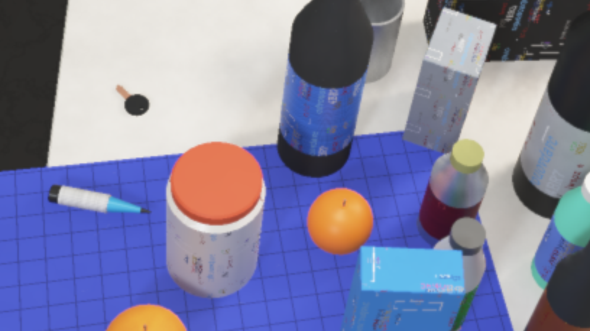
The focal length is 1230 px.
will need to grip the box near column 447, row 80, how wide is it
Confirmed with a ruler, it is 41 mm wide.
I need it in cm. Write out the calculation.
Actual span = 4.1 cm, as given
Answer: 4.1 cm
